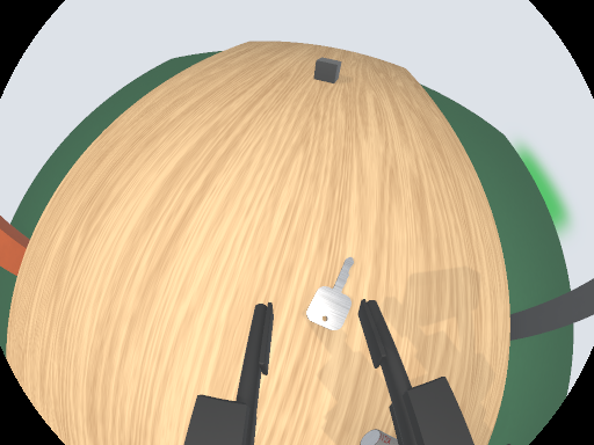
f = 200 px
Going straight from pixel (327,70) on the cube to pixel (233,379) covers 457 mm.
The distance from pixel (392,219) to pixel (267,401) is 176 mm.
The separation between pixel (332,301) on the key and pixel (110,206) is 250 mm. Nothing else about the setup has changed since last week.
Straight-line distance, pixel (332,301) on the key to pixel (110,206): 250 mm.
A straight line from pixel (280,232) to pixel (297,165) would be 79 mm long.
